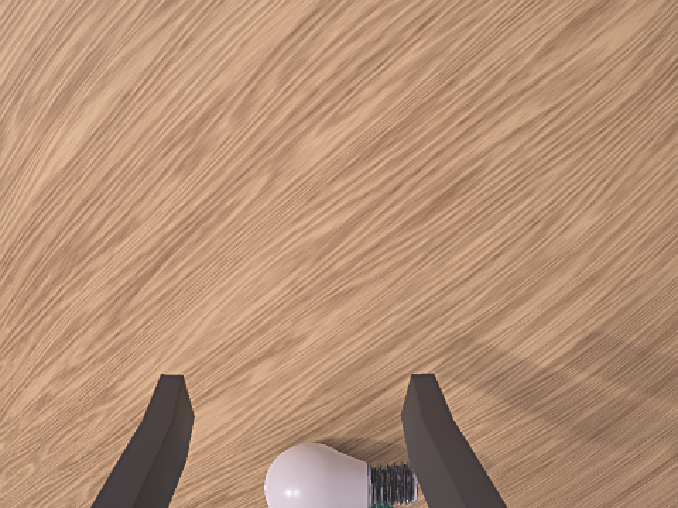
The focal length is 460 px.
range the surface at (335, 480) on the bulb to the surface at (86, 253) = 16.8 cm.
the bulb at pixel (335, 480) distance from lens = 21.1 cm.
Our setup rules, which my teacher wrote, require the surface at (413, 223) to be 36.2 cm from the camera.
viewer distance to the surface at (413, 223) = 19.7 cm.
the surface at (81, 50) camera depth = 16.4 cm.
